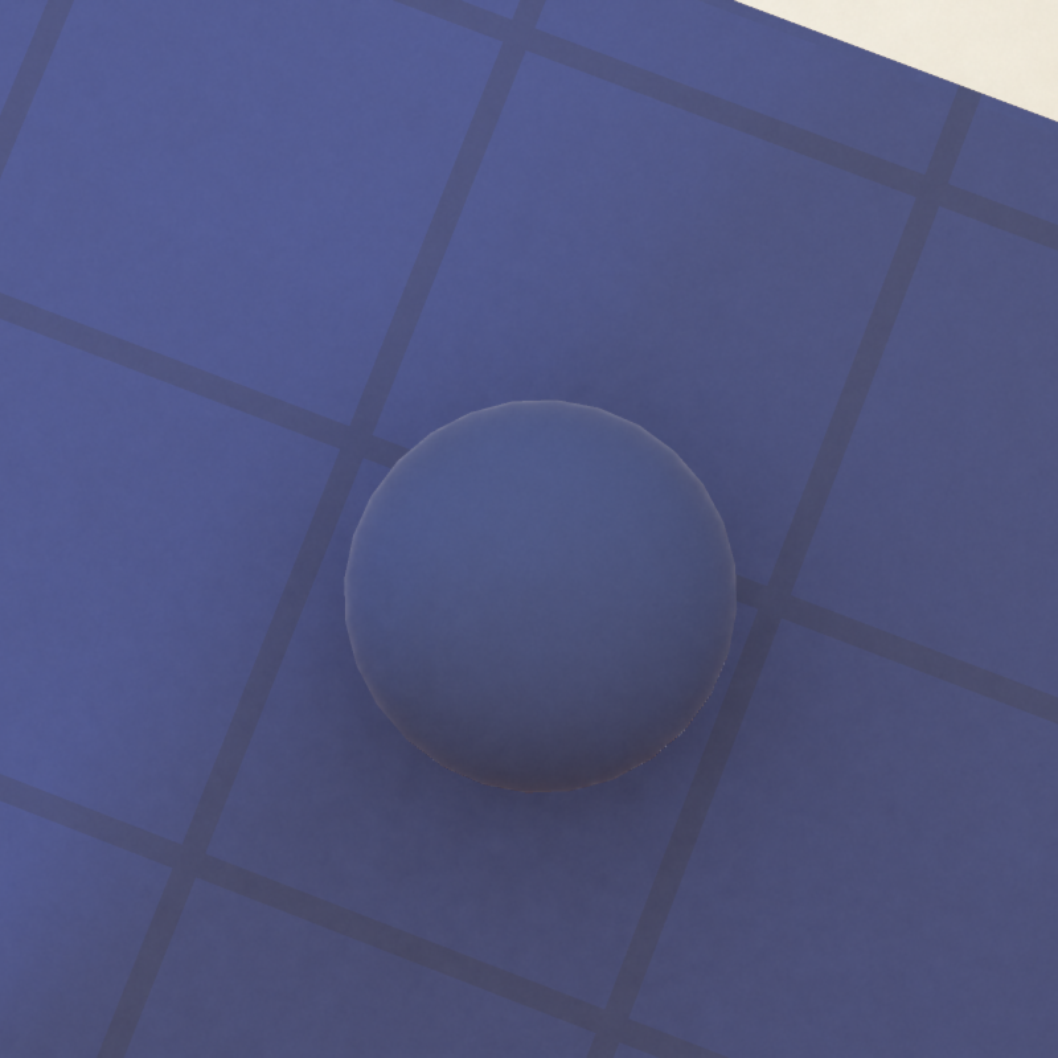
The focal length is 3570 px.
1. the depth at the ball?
0.343 m
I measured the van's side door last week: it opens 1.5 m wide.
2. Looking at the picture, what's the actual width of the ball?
0.039 m
